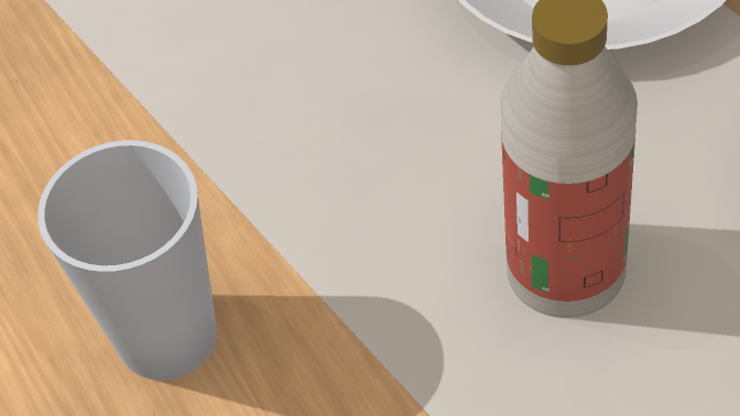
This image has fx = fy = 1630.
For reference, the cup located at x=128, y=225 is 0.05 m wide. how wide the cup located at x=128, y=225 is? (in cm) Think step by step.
Physical size = 5.0 cm (from the question)
There's nothing to calculate: the width is 5.0 cm.
